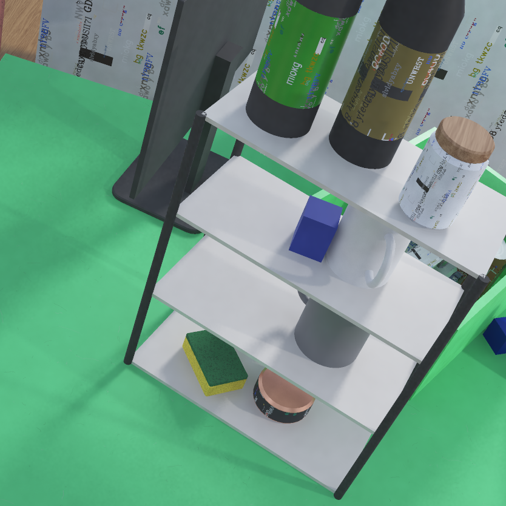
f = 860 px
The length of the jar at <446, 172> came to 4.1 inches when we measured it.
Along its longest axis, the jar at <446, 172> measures 4.1 inches.
